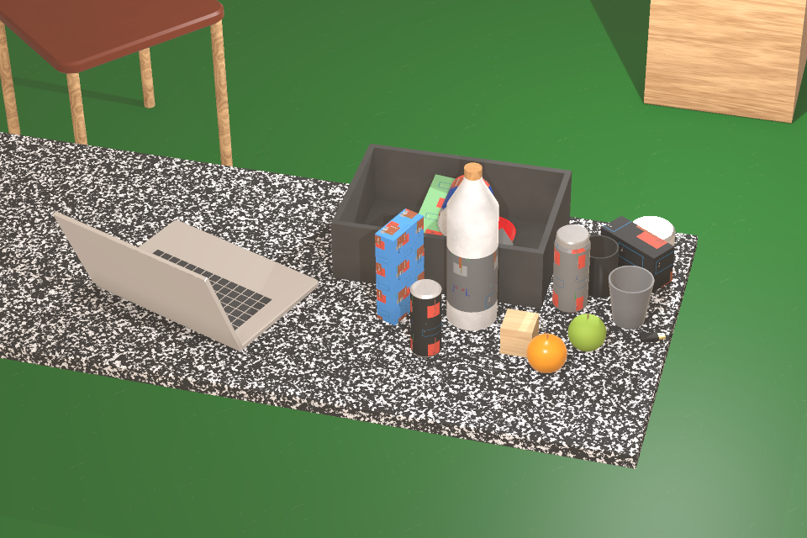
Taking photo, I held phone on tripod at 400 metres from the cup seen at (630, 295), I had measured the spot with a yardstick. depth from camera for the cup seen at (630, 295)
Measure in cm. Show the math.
400 metres can't be right, so I'll go by the picture.
Real size: about 6.7 cm
Edges: (610, 297), (650, 297)
Apparent size = 650 - 610 = 40 px
Focal length: about 2070 px
Distance from the camera = focal length * real size / apparent size = 2070 * 6.7 / 40 = 346.7 cm
